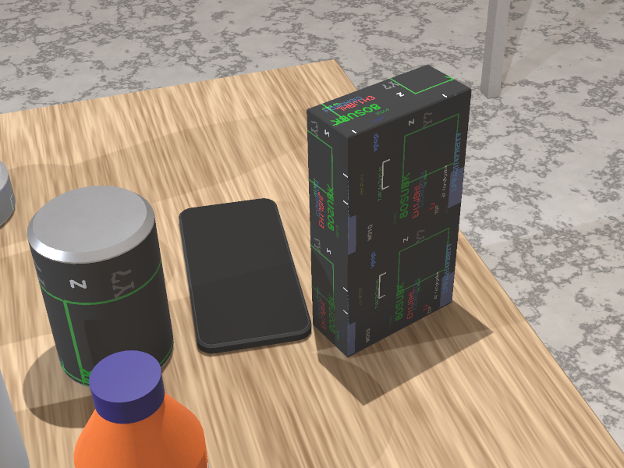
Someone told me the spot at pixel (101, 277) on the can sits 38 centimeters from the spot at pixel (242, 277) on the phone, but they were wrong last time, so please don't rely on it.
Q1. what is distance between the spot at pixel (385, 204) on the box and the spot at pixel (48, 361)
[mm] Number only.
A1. 244

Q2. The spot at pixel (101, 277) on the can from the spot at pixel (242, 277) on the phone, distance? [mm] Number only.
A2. 148

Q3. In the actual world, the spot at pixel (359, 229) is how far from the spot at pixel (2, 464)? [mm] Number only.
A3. 236

